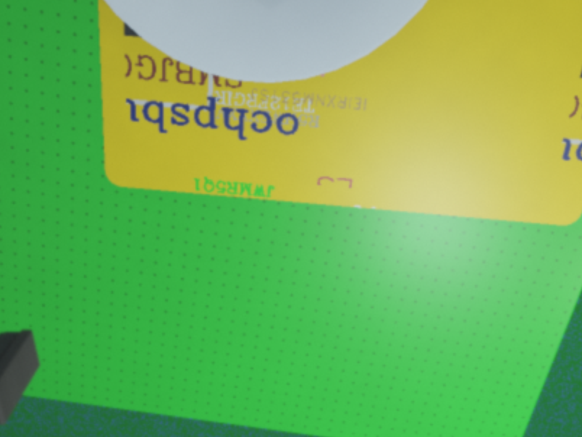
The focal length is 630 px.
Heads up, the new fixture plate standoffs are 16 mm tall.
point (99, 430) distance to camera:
1310 mm
